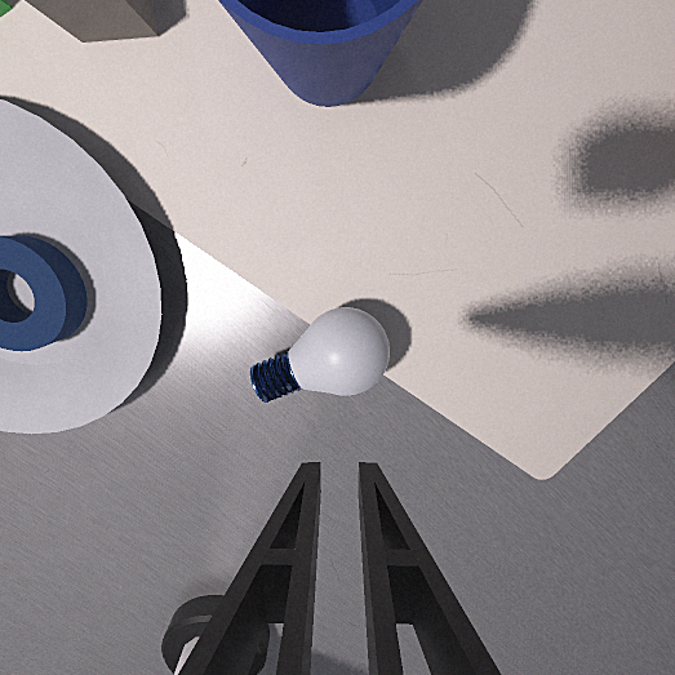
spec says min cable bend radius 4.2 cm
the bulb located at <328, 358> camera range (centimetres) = 19.4
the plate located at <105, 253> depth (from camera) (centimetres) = 22
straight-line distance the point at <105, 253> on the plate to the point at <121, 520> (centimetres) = 21.2
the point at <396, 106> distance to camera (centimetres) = 20.4
